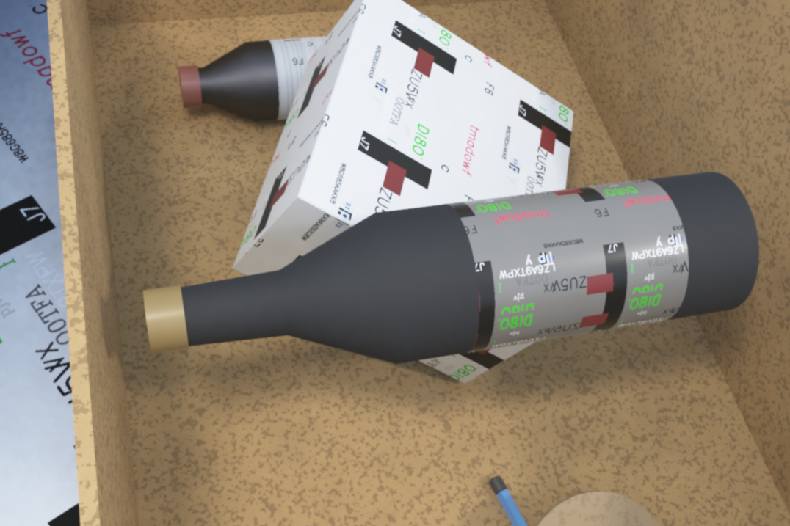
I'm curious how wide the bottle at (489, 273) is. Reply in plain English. The bottle at (489, 273) has a width of 7.4 cm.
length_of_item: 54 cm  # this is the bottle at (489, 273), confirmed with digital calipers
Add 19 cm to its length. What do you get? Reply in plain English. It works out to 73 cm.
